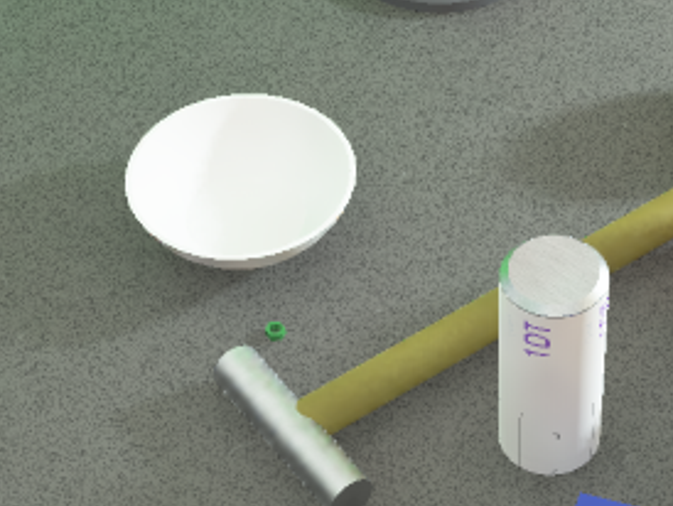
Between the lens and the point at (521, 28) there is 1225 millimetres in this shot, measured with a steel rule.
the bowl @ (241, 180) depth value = 1154 millimetres
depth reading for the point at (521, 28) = 1225 millimetres
